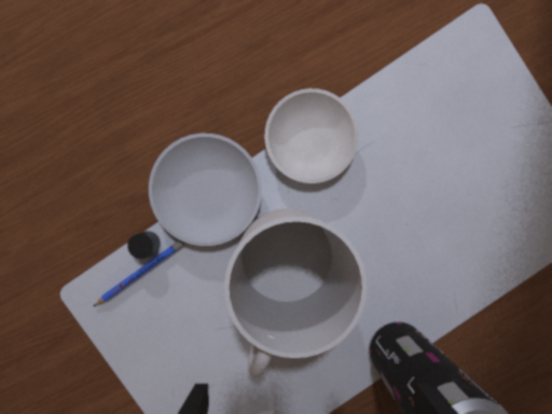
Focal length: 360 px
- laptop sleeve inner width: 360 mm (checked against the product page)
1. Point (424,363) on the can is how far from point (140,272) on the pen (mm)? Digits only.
244
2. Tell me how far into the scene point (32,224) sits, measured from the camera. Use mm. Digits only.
329
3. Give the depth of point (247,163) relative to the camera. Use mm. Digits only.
316
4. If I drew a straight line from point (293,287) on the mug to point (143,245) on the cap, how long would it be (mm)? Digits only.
138
